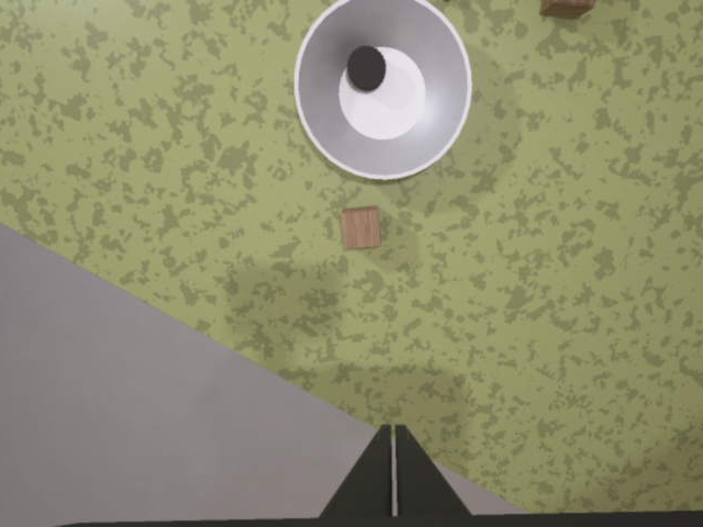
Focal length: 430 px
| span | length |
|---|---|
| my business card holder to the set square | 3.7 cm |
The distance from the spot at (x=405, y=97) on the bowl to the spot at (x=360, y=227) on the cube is 11.2 cm.
